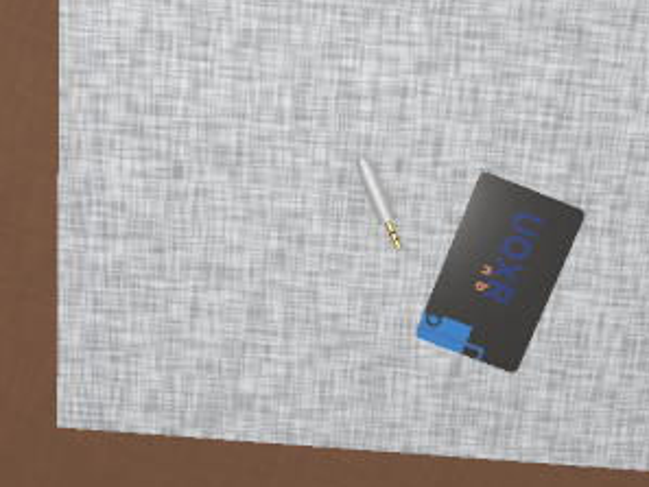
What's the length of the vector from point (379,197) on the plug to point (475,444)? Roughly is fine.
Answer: Roughly 0.13 m
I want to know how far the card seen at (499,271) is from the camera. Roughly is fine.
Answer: Roughly 0.36 m
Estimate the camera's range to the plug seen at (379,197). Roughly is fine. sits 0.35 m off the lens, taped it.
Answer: 0.35 m
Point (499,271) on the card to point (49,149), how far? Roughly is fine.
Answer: Roughly 0.22 m
